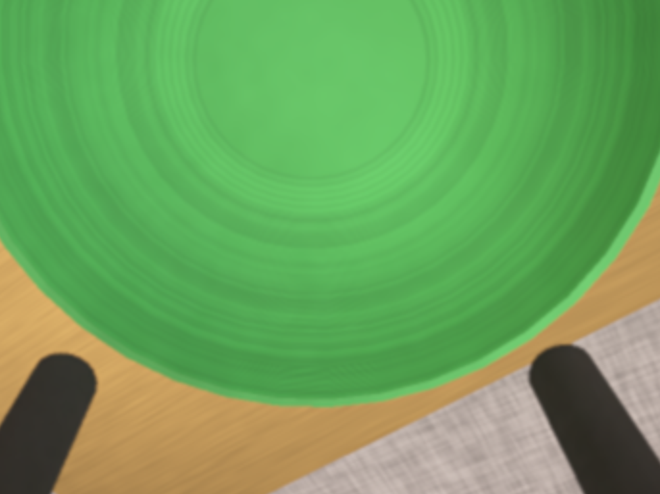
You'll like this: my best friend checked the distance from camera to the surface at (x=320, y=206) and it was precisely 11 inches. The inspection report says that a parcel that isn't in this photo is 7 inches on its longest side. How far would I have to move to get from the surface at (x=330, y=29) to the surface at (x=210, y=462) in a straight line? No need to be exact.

Around 9 inches

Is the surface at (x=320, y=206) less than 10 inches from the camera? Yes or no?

No

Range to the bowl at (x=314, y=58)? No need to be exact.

Around 10 inches

